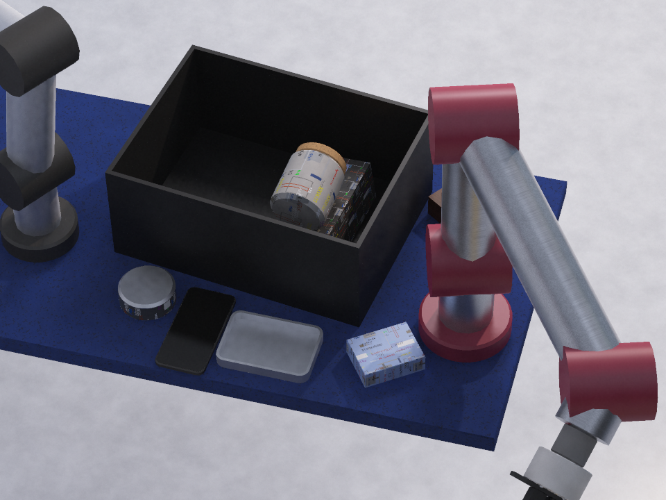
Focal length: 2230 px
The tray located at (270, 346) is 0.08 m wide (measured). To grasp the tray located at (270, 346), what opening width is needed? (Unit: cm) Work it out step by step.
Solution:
True span ≈ 8.0 cm, as given
There's nothing to calculate: the width is 8.0 cm.
